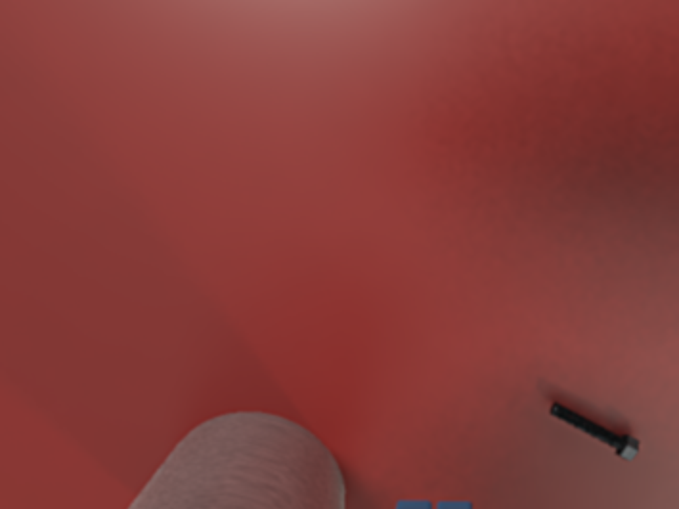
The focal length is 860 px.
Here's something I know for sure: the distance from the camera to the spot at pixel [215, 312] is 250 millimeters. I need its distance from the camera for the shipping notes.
250 millimeters

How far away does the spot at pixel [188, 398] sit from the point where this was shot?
261 millimeters

